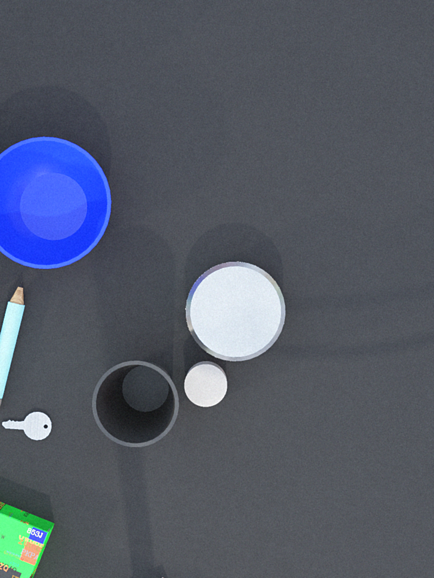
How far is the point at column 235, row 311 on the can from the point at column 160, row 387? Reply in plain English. In the real scene, the point at column 235, row 311 on the can and the point at column 160, row 387 are separated by 3.9 inches, point to point.
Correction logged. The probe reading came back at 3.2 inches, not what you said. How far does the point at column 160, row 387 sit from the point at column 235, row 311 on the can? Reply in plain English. Taking depth into account, the point at column 235, row 311 on the can and the point at column 160, row 387 are 3.2 inches apart.
